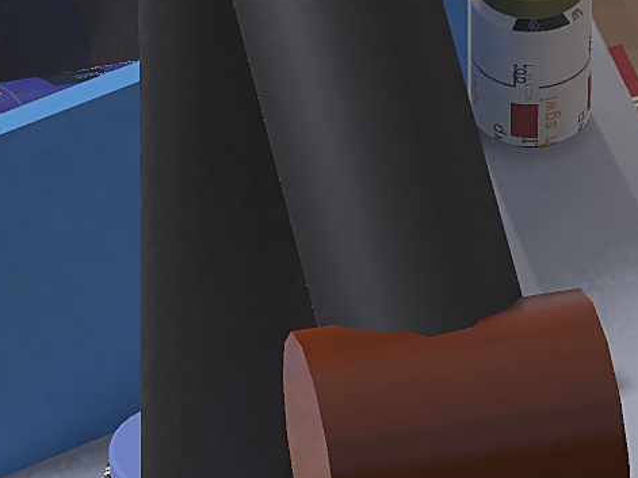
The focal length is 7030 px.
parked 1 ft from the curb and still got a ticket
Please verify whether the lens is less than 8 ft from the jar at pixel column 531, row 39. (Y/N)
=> N
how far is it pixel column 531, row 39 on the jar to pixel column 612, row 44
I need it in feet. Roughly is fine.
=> approximately 5 ft
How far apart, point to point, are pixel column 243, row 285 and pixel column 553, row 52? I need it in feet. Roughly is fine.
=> approximately 2 ft
